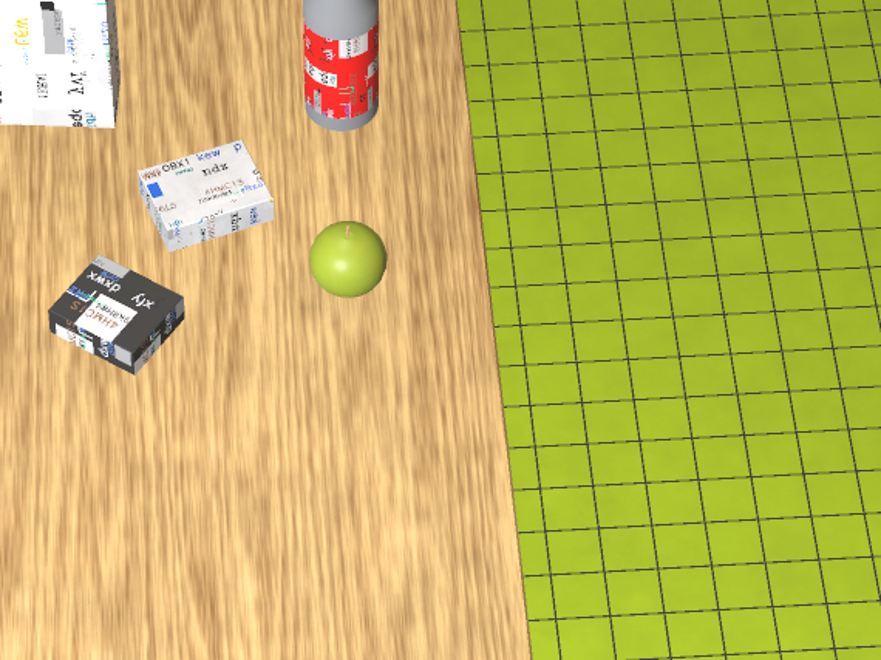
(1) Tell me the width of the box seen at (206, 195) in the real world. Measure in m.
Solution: 0.09 metres
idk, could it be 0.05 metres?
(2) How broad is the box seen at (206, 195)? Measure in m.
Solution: 0.09 metres
